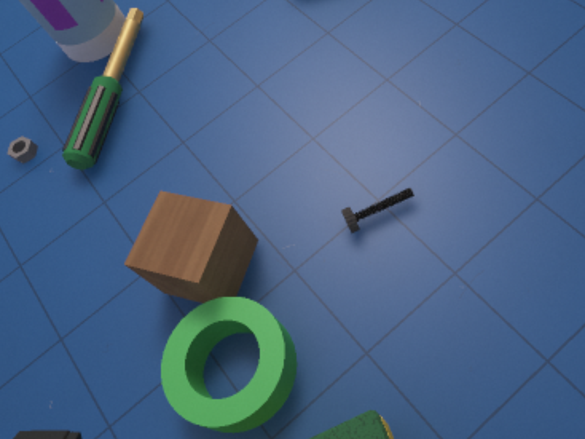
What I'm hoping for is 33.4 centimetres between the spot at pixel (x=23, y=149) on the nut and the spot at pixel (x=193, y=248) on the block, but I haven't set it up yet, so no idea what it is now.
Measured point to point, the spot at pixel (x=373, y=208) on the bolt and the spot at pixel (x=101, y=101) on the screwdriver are 16.9 centimetres apart.
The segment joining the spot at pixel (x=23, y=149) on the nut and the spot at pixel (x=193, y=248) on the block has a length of 16.3 centimetres.
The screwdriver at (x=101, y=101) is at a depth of 33.2 centimetres.
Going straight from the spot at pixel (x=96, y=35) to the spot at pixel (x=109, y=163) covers 8.5 centimetres.
